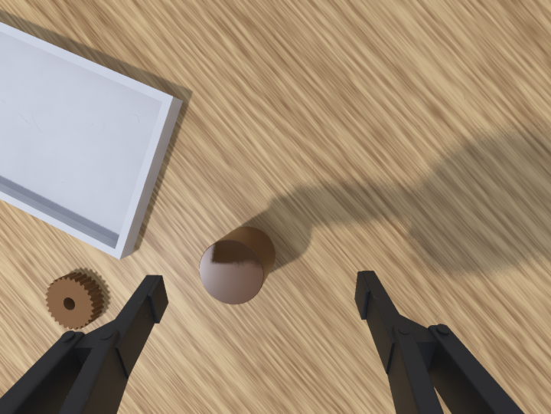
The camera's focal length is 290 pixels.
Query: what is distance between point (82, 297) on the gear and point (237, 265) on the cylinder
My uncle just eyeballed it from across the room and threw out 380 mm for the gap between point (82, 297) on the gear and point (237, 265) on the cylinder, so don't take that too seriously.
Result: 153 mm
